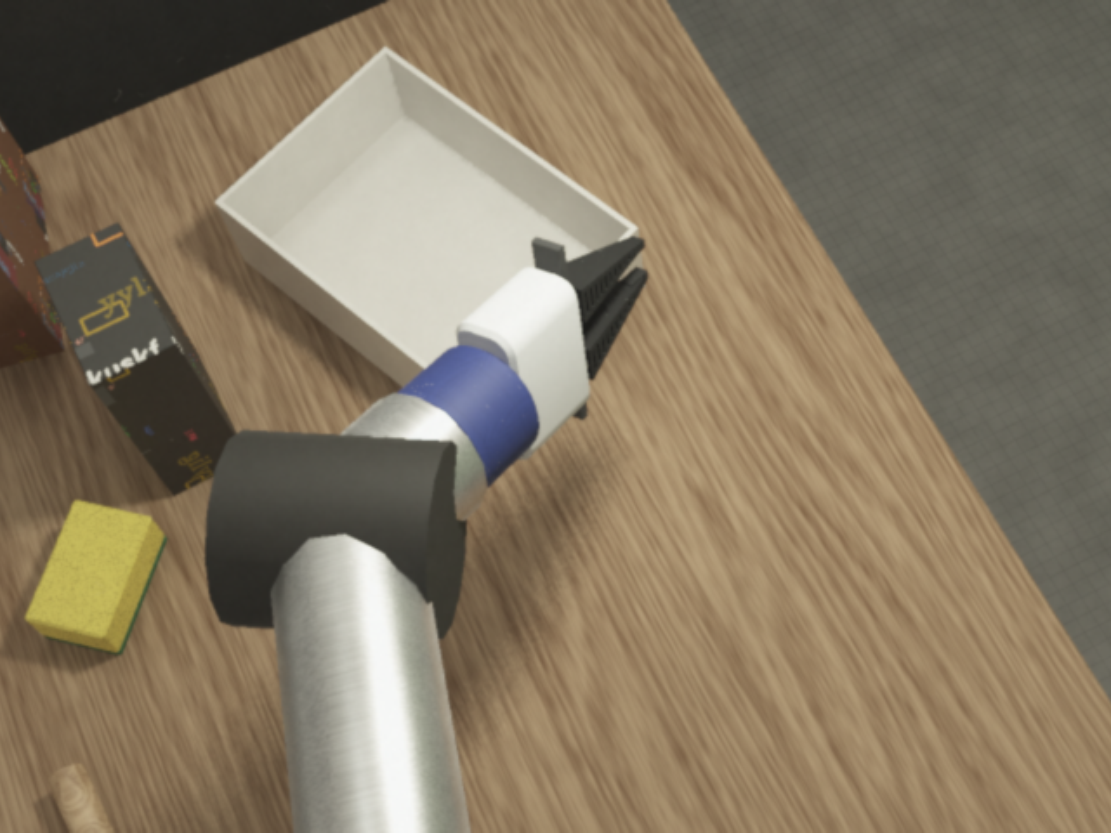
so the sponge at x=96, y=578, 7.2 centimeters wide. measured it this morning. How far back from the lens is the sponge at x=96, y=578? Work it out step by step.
Real size = 7.2 cm (given)
Edge pixels: (51, 559), (145, 596)
Size in the image = sqrt((145 - 51)^2 + (596 - 559)^2) = 101 px
Focal length: about 1820 px
Distance = focal length * real size / size in the image = 1820 * 7.2 / 101 = 129.7 cm
